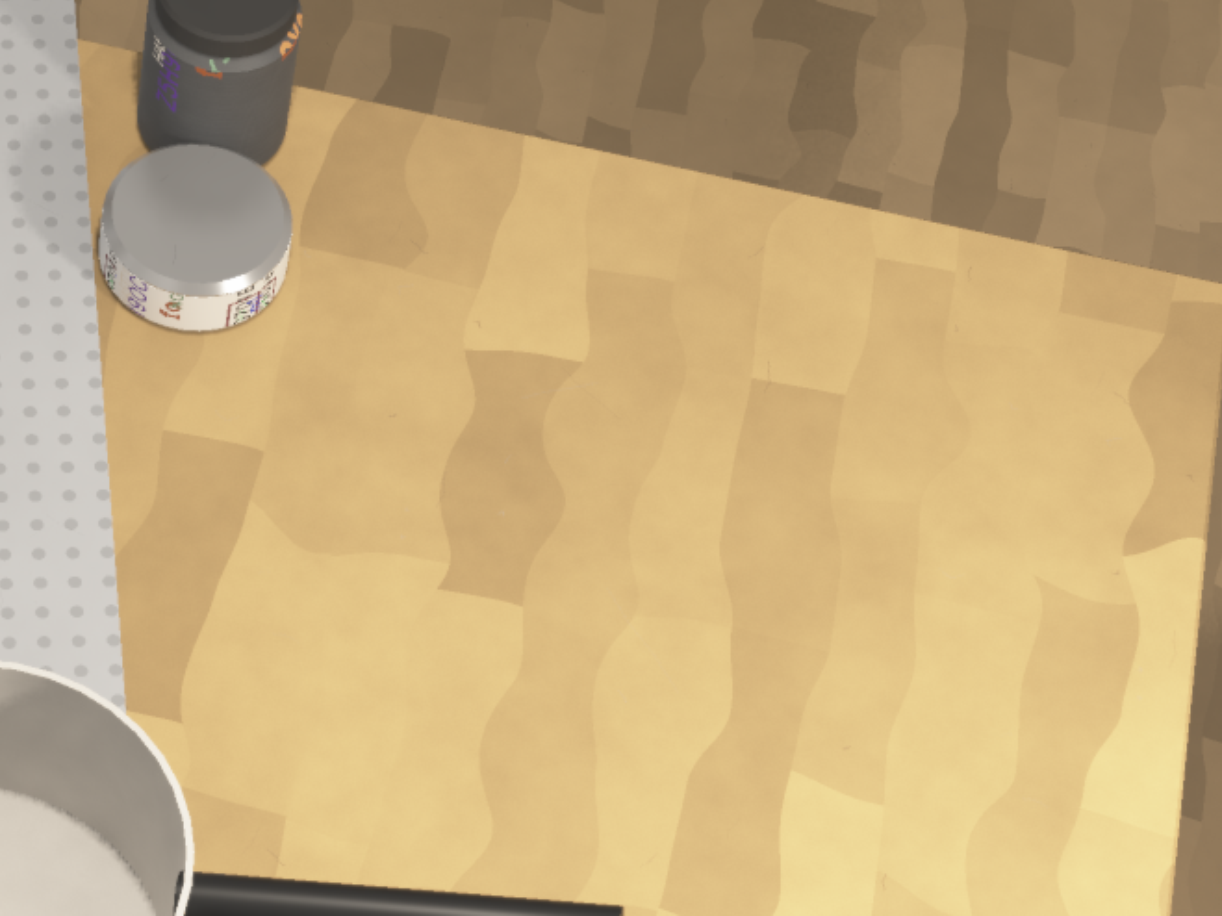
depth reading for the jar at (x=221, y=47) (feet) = 6.7
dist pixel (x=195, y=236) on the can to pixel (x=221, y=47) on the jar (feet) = 0.3
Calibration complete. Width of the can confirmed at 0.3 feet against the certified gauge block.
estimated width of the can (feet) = 0.3
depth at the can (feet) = 7.4
